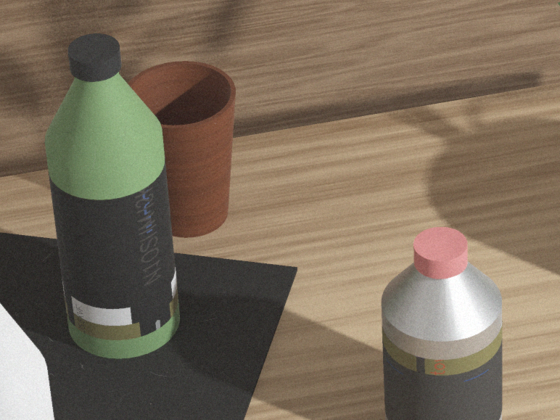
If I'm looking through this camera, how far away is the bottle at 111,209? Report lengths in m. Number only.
1.54
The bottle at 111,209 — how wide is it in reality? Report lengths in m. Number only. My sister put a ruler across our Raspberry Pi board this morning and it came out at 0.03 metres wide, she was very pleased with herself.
0.07
